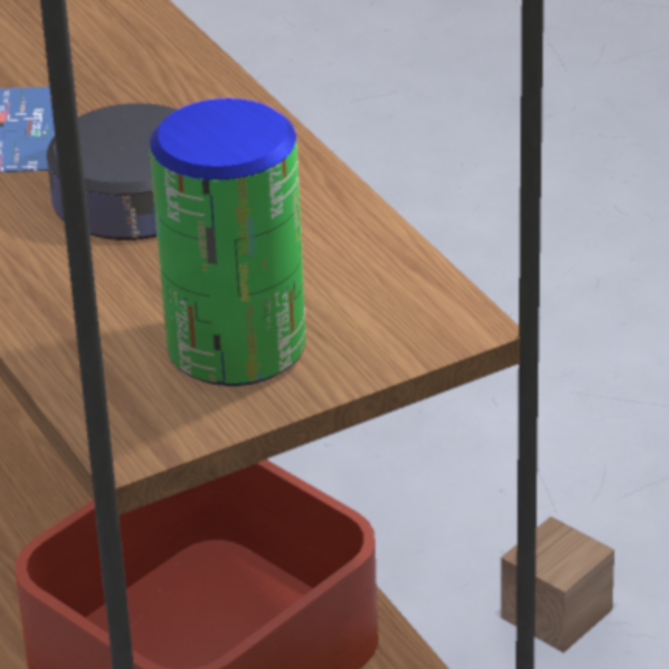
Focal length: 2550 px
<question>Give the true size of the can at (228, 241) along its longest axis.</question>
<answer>~5.3 in.</answer>
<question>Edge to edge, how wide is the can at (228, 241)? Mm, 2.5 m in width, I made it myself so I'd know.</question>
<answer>About 2.5 in, going by the photo. Is 2.5 m a typo?</answer>
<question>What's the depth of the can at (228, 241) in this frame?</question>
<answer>~44.9 in.</answer>
